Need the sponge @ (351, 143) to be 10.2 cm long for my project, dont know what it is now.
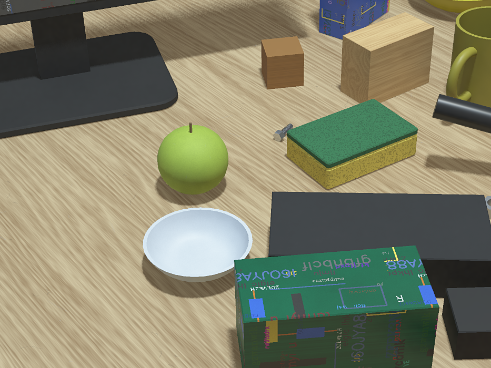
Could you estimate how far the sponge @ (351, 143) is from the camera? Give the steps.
Real size ~ 11.2 cm
Endpoints: (296, 164), (408, 122)
Size in pixels = sqrt((408 - 296)**2 + (164 - 122)**2) = 120 px
Focal length ~ 1000 px
Depth = focal length * real size / size in pixels = 1000 * 11.2 / 120 = 93.3 cm
